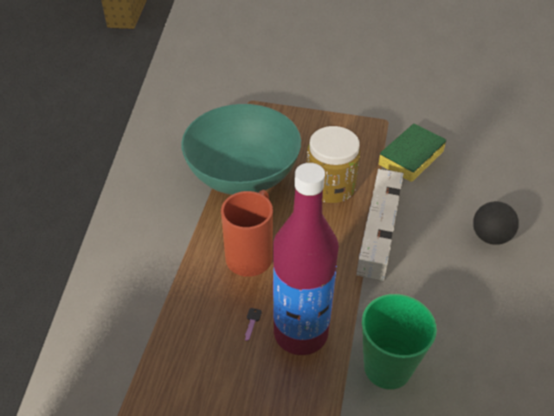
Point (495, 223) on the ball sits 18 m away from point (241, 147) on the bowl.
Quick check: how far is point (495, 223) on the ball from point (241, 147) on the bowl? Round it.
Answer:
I think there's been a mix-up: it looks like 18 inches, not 18 m.
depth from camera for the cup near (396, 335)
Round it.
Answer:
approximately 33 inches
